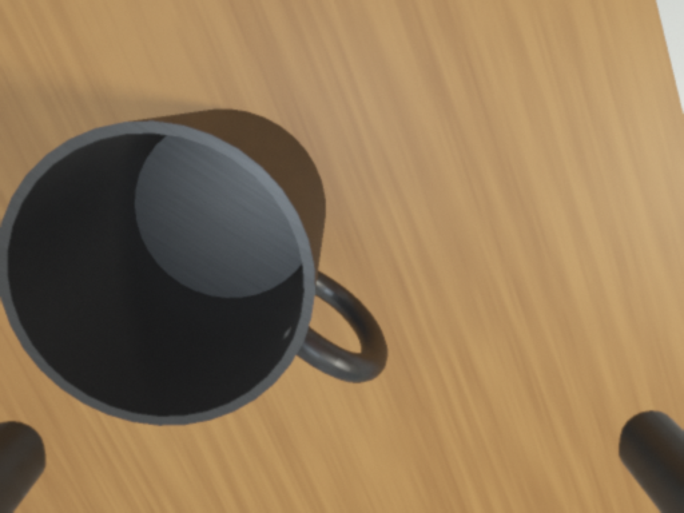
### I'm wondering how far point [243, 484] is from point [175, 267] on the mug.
11.8 cm.

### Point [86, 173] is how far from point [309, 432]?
17 cm.

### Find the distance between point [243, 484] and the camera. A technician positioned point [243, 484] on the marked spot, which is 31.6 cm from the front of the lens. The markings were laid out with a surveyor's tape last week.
31.6 cm.

